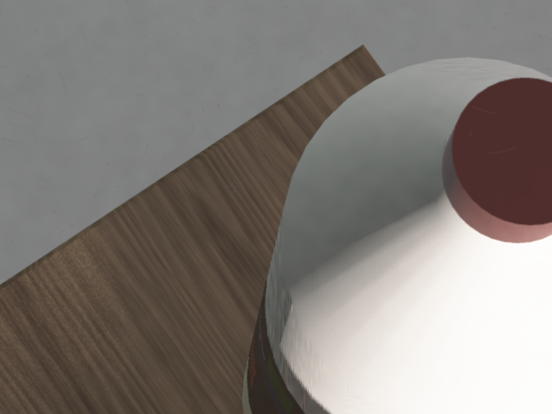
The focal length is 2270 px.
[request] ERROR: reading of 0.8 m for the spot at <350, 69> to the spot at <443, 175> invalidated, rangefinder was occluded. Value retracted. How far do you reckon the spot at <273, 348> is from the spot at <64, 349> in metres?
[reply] approx. 0.173 m
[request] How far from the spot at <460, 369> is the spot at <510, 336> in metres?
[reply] approx. 0.015 m
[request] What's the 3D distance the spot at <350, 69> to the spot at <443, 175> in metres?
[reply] approx. 0.319 m
